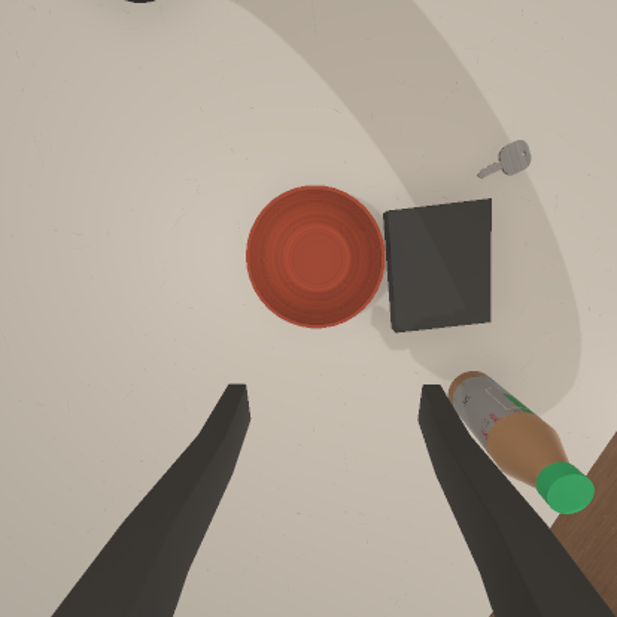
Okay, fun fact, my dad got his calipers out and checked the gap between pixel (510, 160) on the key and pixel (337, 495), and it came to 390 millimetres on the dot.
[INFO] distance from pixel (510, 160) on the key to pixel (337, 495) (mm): 390
